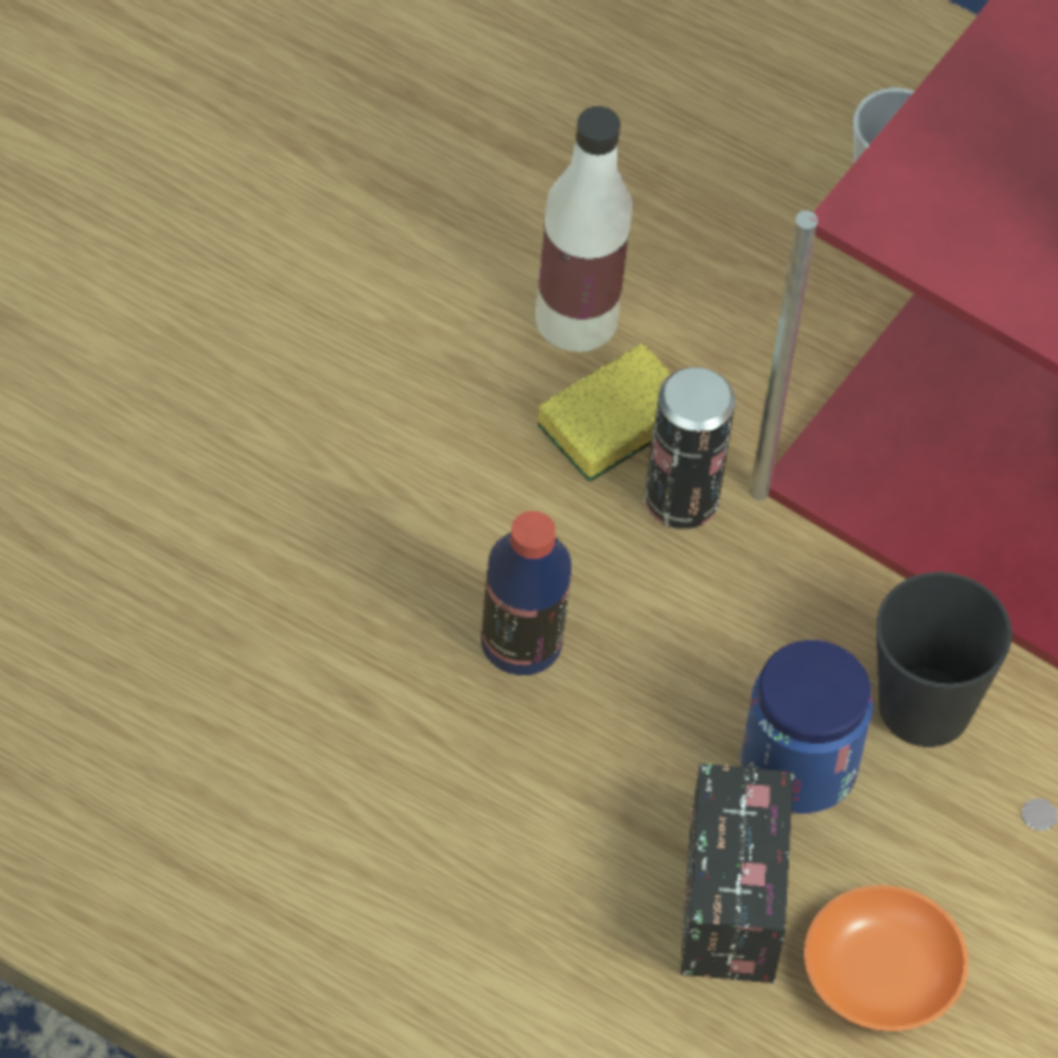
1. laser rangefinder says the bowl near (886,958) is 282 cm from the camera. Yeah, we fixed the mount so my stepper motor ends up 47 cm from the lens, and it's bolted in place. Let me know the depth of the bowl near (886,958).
282 cm
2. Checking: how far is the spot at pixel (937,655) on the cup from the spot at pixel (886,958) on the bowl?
19 cm
